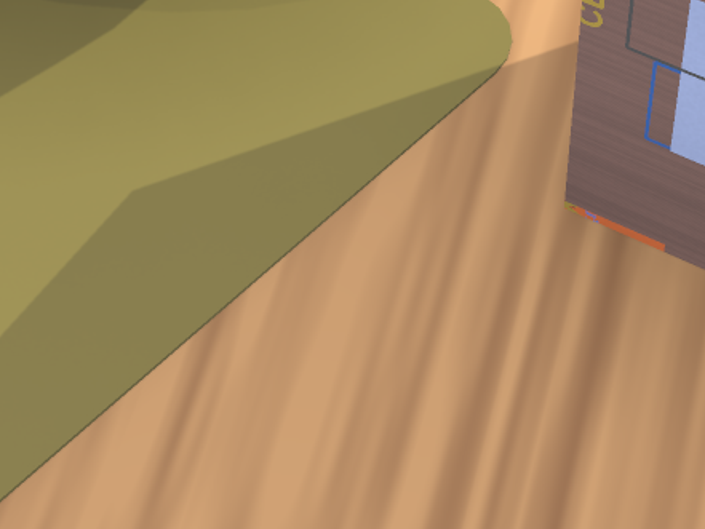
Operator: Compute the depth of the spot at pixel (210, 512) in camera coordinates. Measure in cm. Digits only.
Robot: 33.8
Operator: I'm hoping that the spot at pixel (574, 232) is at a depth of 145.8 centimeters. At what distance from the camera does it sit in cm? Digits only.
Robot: 37.1
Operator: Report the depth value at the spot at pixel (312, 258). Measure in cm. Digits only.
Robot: 36.8
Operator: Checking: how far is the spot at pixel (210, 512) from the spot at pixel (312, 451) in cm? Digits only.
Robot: 1.8
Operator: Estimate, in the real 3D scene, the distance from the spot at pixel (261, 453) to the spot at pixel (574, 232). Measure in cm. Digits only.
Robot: 6.4
